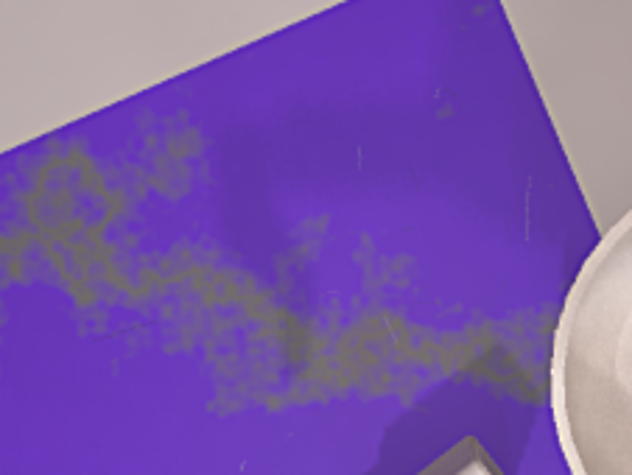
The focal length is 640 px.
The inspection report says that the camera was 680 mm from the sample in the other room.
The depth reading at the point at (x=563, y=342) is 143 mm.
